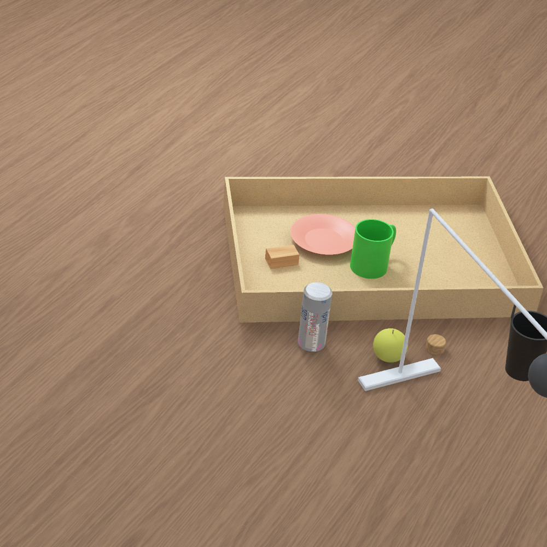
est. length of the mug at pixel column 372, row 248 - 0.12 m
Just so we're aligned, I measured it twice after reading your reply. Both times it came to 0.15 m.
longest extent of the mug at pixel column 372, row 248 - 0.15 m
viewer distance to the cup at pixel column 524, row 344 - 2.01 m
